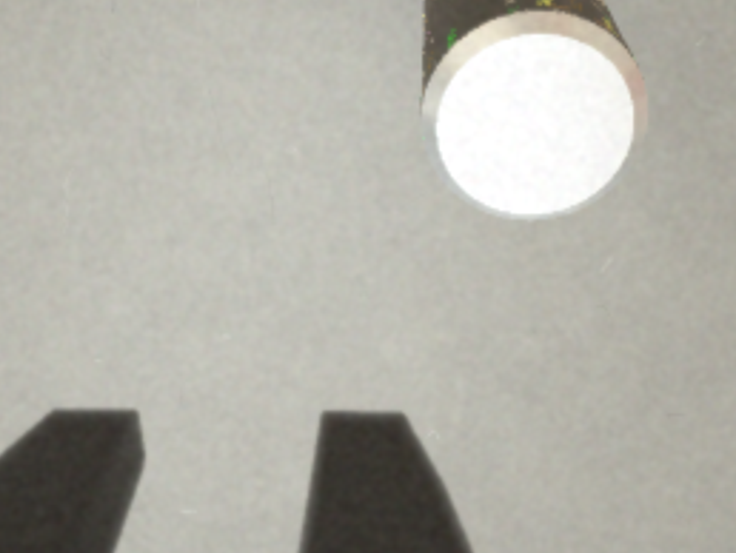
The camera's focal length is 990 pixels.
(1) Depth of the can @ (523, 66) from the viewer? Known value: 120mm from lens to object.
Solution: 120mm
